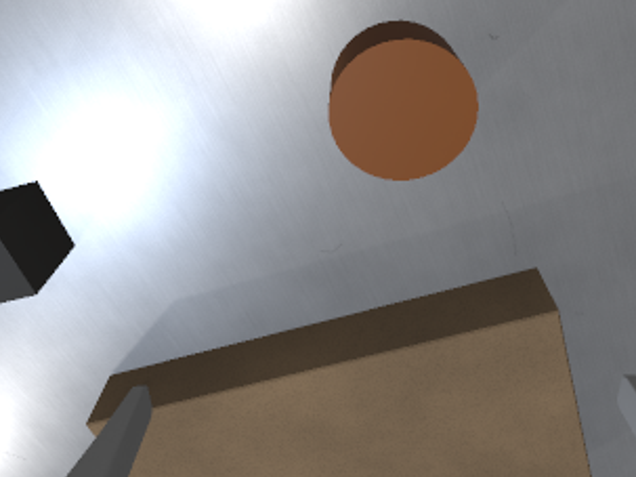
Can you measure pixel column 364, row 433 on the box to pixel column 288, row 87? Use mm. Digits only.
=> 157
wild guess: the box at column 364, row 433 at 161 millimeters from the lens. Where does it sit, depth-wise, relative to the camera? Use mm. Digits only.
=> 257
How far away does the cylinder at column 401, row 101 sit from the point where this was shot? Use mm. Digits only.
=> 169
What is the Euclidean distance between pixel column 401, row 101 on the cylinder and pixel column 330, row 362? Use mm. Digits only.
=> 118
